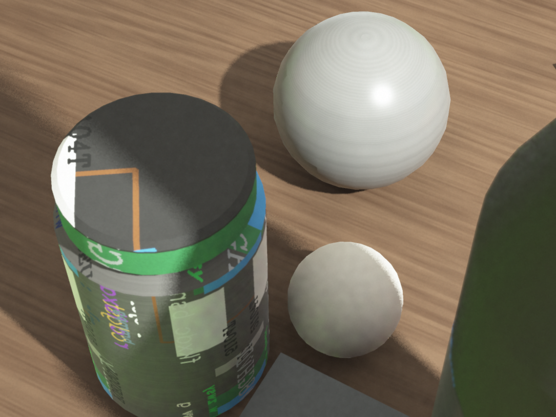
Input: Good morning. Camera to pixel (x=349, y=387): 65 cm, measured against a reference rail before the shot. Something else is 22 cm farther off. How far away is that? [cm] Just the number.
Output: 87
